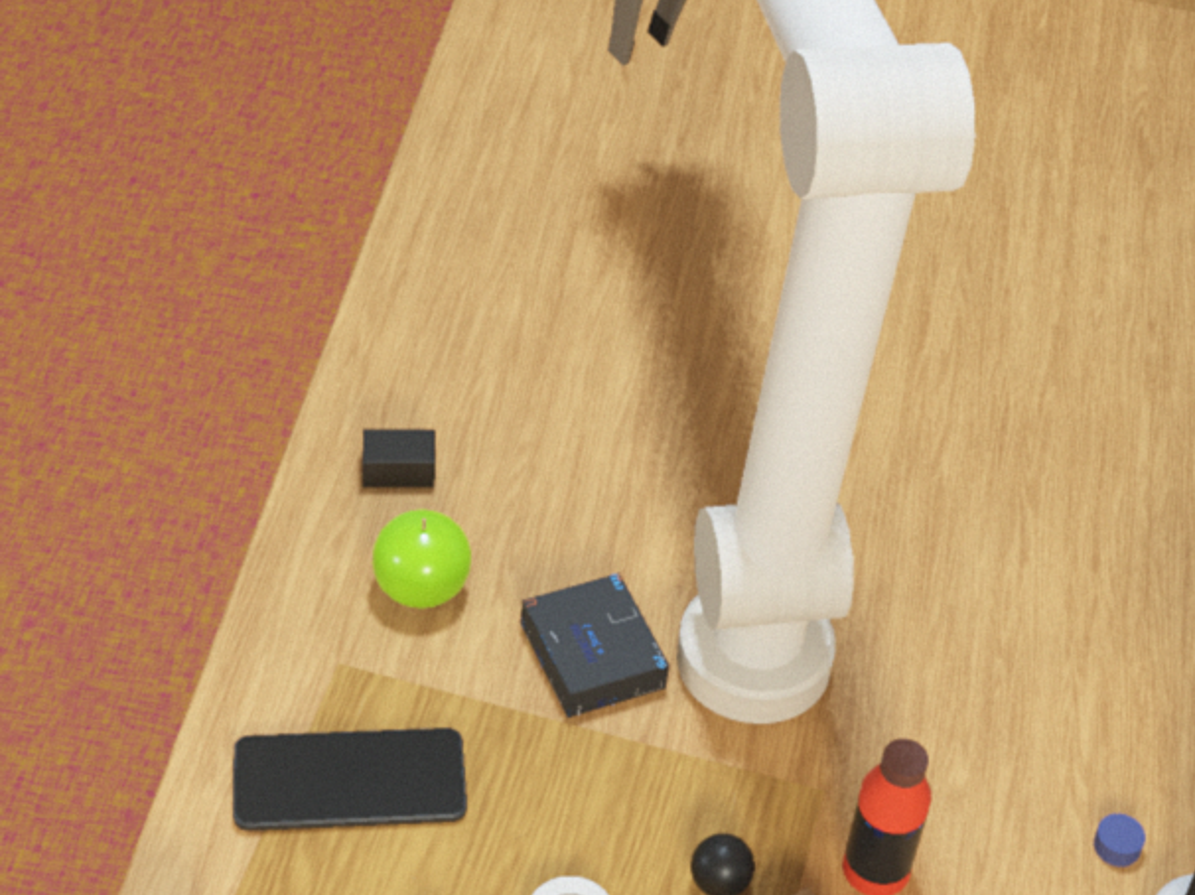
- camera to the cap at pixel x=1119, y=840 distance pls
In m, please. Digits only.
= 1.81
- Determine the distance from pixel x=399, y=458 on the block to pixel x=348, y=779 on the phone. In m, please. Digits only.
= 0.27
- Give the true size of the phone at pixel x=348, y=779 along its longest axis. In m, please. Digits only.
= 0.15
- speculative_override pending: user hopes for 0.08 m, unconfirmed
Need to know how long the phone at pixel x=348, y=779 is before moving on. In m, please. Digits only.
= 0.15
